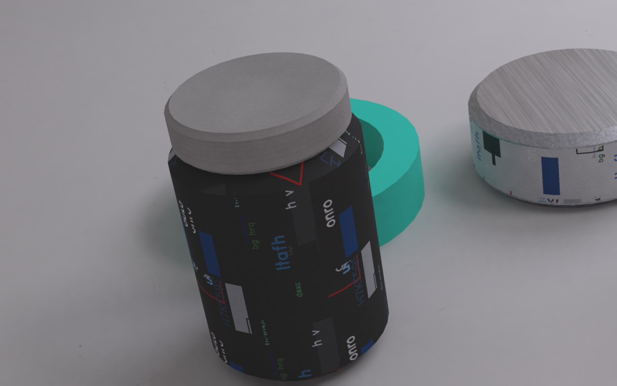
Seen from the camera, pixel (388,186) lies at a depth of 470 millimetres.
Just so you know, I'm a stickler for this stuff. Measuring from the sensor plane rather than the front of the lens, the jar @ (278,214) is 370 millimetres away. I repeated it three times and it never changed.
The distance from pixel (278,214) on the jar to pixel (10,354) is 144 millimetres.
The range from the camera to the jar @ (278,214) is 370 millimetres.
